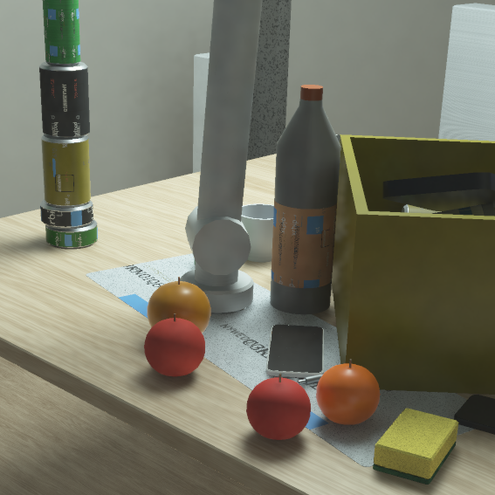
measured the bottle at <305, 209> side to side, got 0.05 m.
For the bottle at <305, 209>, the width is 0.05 m.
